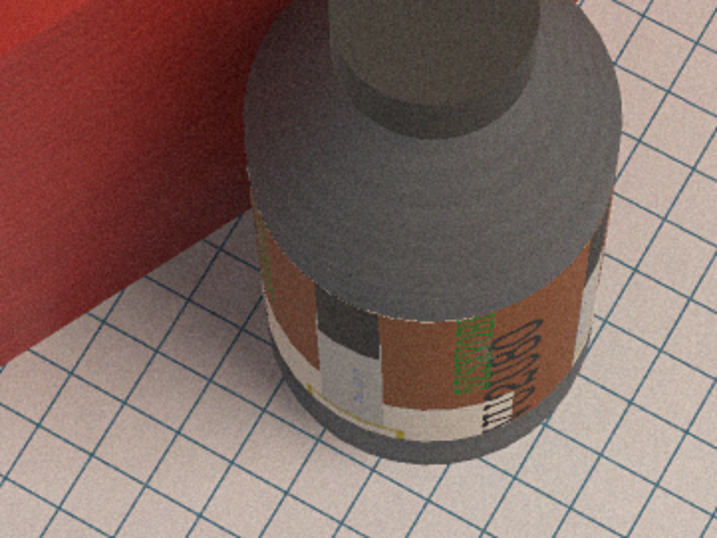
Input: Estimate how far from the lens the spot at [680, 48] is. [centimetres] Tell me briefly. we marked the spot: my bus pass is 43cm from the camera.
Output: It's about 62cm away.
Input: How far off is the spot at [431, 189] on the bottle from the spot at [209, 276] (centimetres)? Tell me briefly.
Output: Around 12cm.
